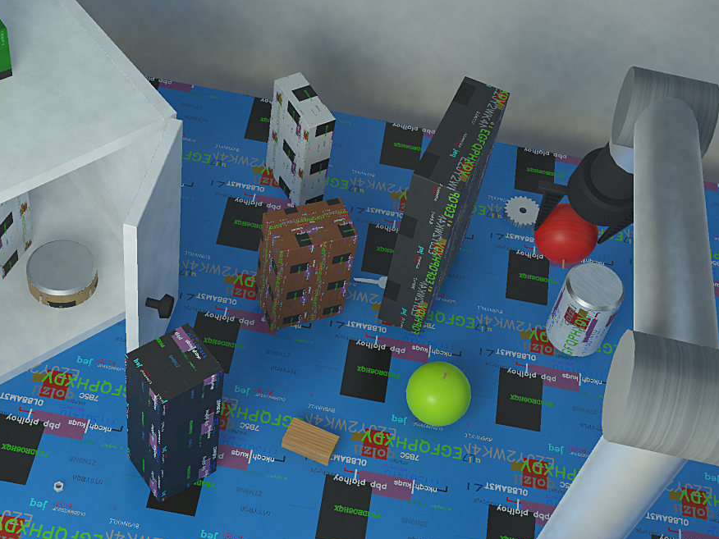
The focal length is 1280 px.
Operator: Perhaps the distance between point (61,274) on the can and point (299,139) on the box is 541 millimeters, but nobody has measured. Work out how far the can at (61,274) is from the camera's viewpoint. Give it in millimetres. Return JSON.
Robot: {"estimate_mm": 1548}
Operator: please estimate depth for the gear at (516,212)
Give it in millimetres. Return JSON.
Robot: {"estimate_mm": 1758}
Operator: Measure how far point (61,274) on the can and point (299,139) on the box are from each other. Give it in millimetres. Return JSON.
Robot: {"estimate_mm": 342}
